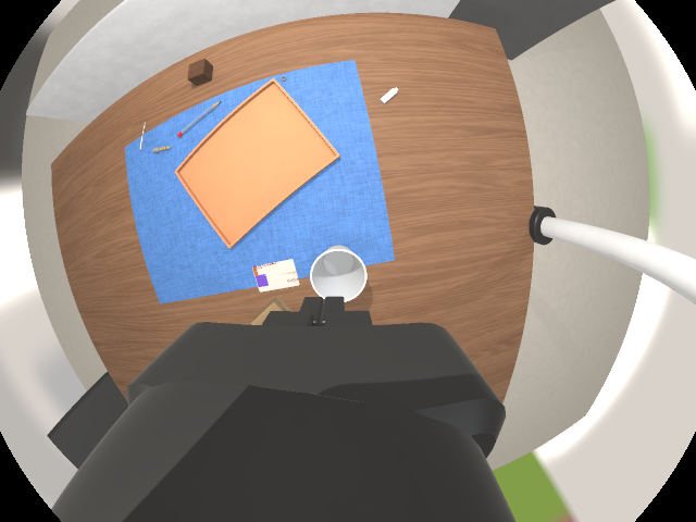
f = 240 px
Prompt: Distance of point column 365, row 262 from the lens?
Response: 0.452 metres.

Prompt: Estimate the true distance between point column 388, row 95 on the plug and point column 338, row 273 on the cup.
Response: 0.35 metres.

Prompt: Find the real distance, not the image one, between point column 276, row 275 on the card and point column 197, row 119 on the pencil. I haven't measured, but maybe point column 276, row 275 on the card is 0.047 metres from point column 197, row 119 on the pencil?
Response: 0.362 metres.

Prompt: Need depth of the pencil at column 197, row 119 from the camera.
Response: 0.354 metres.

